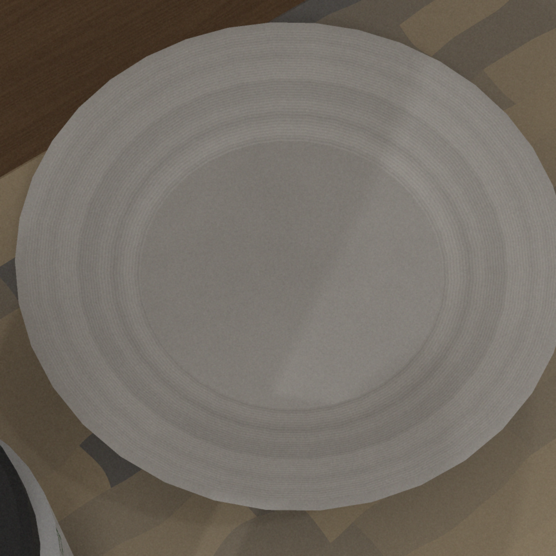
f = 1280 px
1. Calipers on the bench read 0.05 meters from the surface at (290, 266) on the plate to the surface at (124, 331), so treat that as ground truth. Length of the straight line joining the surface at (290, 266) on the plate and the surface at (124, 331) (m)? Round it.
0.05
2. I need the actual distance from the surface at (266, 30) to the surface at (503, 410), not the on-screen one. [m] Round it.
0.13
